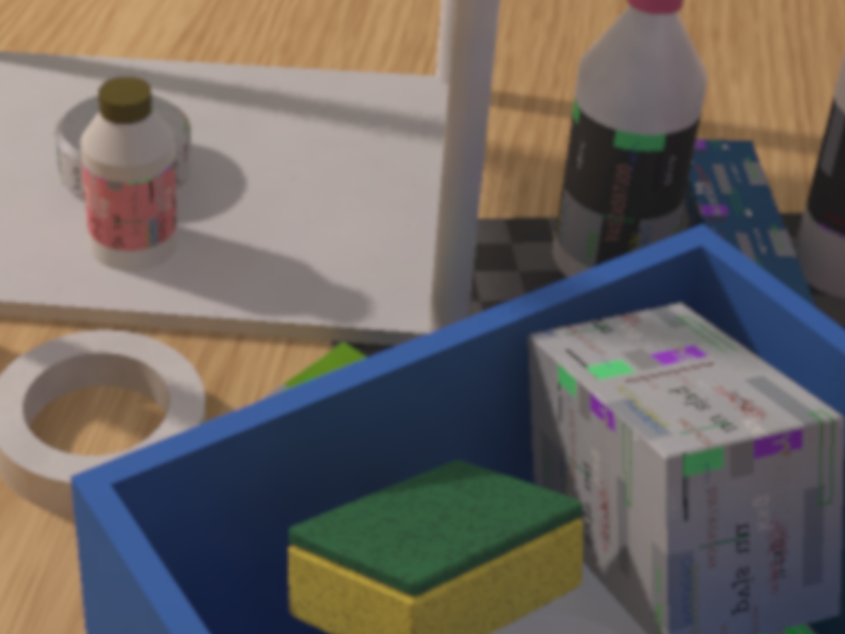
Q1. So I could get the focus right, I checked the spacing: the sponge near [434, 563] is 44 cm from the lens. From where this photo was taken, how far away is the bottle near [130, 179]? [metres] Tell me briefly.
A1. 0.732 metres from the camera.

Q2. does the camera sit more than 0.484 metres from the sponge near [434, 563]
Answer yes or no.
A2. no

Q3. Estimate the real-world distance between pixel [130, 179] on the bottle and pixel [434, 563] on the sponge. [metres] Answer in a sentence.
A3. I get 0.327 metres.

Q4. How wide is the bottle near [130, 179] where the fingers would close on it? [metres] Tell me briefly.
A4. 0.043 metres

